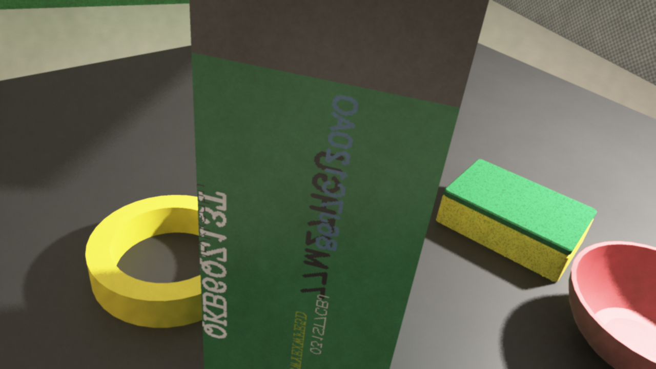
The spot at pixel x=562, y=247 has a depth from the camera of 396 millimetres.
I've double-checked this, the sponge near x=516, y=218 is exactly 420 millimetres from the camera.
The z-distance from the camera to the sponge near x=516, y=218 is 420 millimetres.
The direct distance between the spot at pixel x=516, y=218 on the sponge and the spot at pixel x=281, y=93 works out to 347 millimetres.
